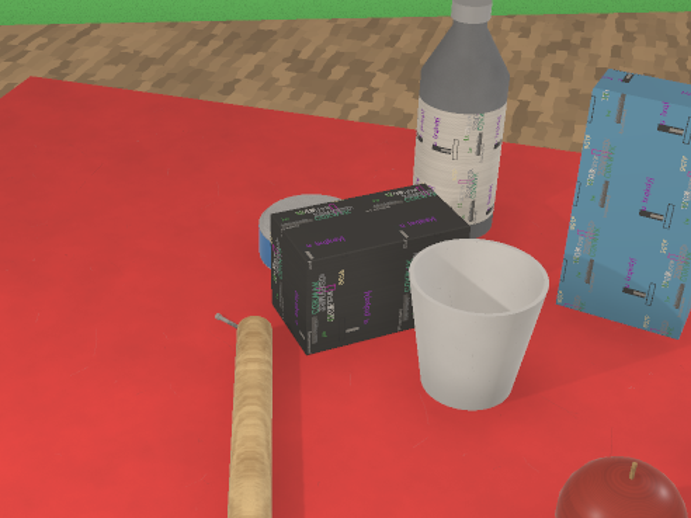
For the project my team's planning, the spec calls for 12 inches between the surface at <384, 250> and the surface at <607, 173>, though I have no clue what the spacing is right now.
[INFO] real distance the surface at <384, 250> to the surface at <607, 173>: 6.4 inches
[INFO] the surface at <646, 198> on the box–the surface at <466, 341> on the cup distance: 6.9 inches
